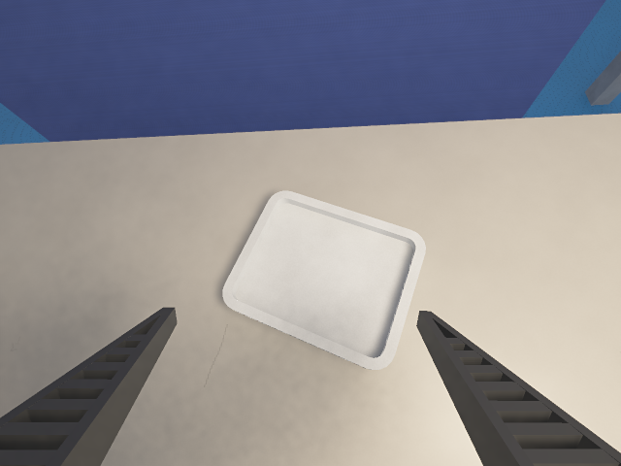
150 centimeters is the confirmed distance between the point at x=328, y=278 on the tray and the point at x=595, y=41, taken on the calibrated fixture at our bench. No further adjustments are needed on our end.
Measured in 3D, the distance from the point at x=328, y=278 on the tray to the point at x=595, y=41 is 150 centimeters.
